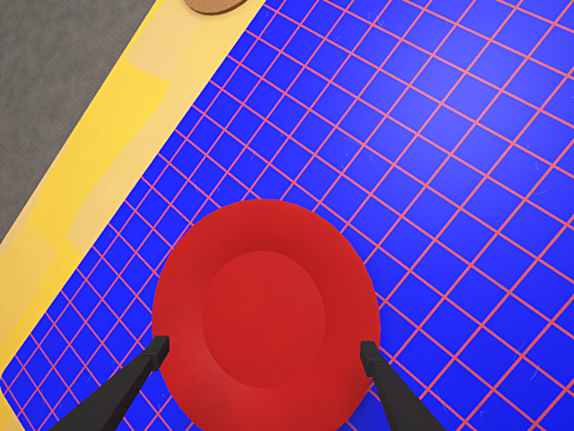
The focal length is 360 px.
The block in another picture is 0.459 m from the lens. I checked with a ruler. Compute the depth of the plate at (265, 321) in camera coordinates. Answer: 0.255 m
